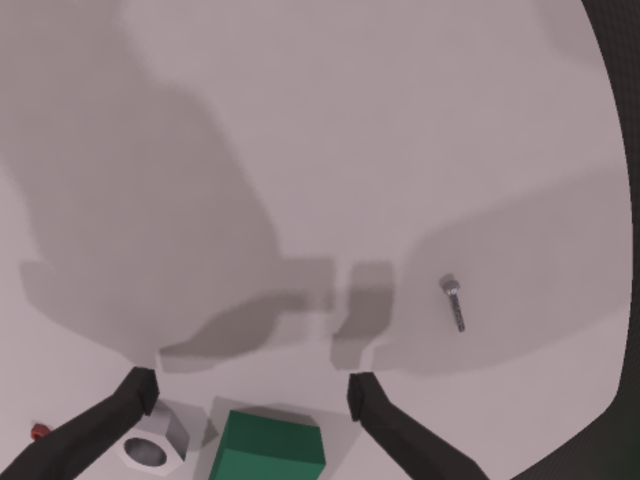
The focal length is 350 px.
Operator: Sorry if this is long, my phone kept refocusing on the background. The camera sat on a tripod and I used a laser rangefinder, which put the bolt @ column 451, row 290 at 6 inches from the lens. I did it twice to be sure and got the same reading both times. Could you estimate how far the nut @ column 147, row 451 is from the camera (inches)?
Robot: 6 inches
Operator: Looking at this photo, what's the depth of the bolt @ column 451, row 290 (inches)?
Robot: 6 inches
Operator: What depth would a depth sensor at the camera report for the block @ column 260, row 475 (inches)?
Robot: 6 inches
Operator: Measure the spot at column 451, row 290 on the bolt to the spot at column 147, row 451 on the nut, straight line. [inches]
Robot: 7 inches
